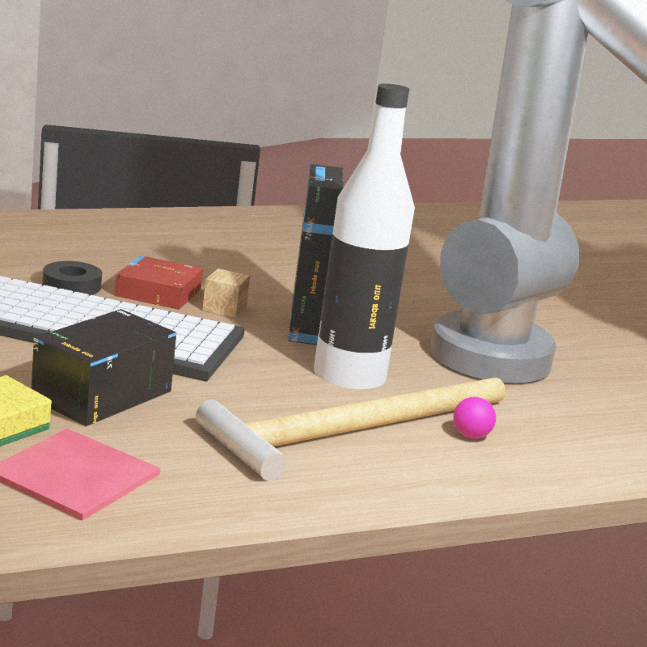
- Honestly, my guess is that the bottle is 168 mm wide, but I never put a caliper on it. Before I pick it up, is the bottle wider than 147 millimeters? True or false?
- False.
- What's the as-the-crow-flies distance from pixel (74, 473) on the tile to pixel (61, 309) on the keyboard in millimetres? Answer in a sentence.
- The segment joining pixel (74, 473) on the tile and pixel (61, 309) on the keyboard has a length of 343 millimeters.
